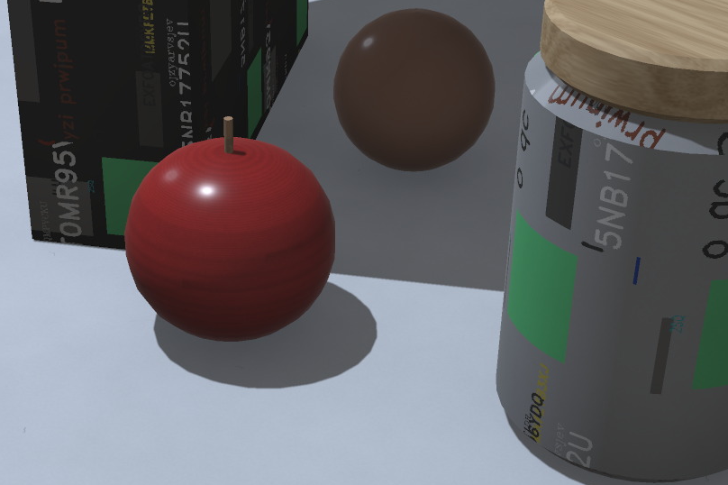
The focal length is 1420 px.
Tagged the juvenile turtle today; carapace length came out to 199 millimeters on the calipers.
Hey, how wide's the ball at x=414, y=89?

55 millimeters.

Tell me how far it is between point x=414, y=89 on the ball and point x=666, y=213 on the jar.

169 millimeters.

